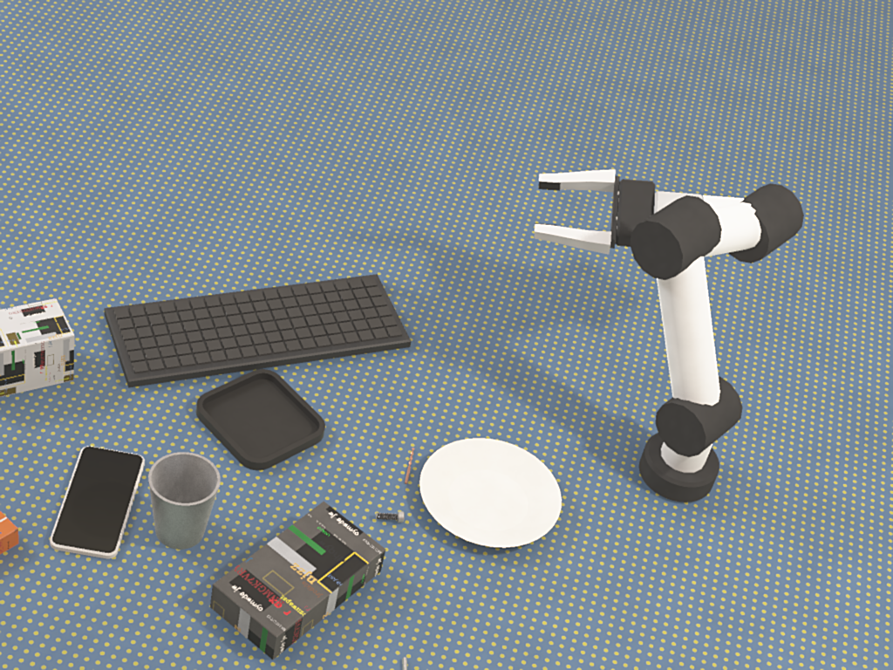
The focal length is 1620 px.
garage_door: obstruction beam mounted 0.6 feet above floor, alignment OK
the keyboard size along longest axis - 1.2 feet
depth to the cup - 5.8 feet
